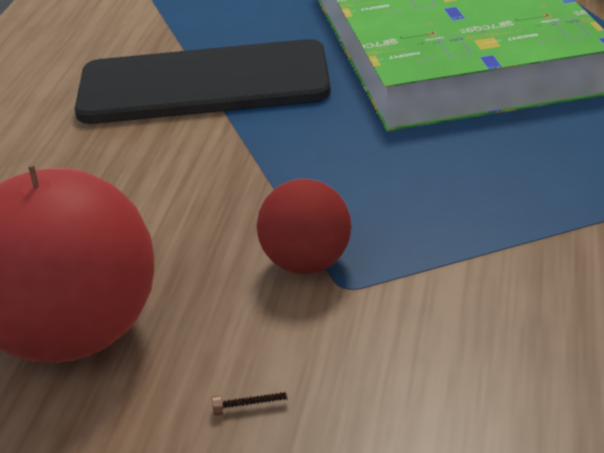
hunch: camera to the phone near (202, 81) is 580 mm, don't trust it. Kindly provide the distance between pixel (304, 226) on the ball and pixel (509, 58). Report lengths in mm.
Roughly 195 mm.

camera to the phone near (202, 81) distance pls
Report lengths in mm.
Maybe 701 mm.

